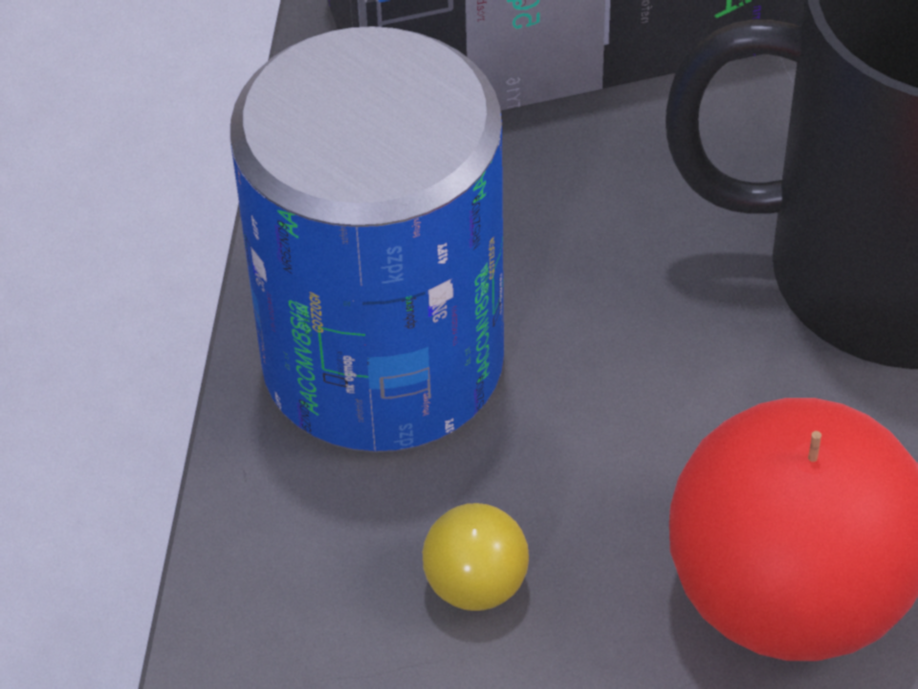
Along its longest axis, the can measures 13 centimetres.
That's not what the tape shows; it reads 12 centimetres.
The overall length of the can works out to 12 centimetres.
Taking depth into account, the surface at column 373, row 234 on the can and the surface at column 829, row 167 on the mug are 13 centimetres apart.
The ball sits 62 centimetres from the camera.
